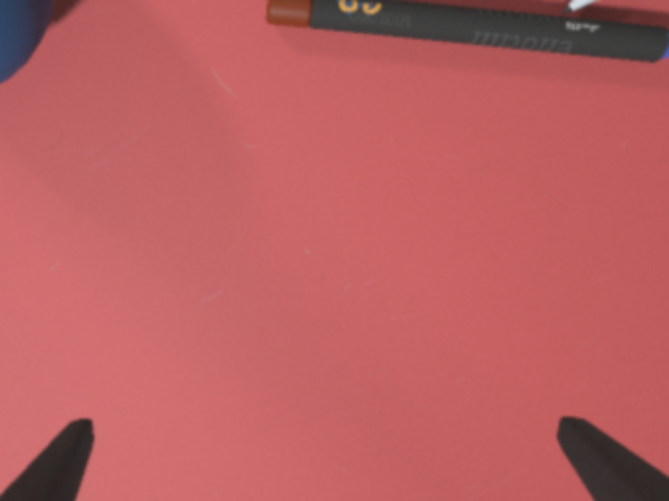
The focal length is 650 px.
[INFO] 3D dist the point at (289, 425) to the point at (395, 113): 127mm
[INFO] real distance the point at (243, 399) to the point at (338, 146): 105mm
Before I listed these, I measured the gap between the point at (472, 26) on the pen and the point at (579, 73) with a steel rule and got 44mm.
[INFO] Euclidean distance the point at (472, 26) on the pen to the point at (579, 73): 44mm
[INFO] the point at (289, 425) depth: 258mm
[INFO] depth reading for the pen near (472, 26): 205mm
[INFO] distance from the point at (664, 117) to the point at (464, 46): 73mm
